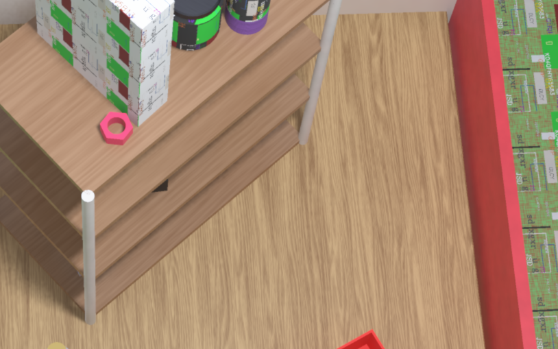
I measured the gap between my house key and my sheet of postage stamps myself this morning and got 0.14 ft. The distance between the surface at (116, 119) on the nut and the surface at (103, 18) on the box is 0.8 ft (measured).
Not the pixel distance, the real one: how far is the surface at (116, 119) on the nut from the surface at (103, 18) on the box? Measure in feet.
0.8 ft
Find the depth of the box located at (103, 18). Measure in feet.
8.7 ft
